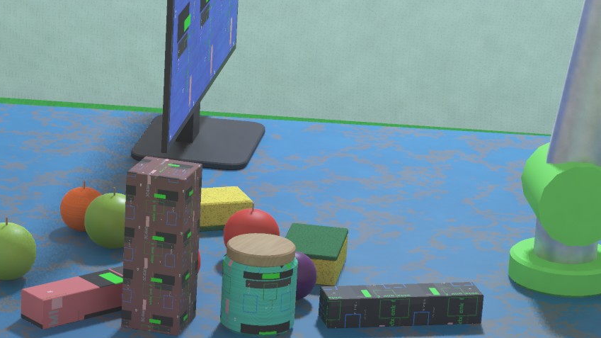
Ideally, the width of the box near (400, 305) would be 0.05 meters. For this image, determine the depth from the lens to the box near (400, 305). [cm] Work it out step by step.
True span ≈ 5.1 cm
Opposite edges: (400, 284), (401, 325)
Apparent span = sqrt((401 - 400)^2 + (325 - 284)^2) = 41 px
Focal length ≈ 2410 px
Depth = focal length * true span / apparent span = 2410 * 5.1 / 41 = 299.8 cm
